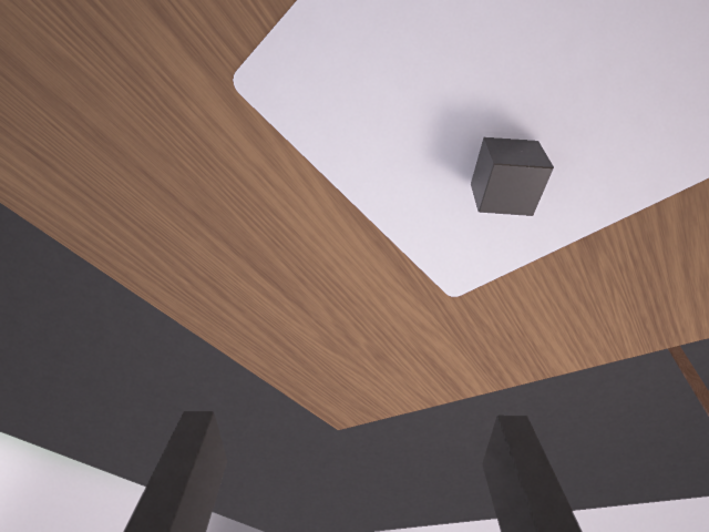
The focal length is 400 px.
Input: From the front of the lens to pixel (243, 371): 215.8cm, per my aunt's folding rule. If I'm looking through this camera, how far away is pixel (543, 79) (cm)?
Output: 30
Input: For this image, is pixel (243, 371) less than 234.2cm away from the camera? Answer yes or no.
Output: yes
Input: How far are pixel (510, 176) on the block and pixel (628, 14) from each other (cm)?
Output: 12.6
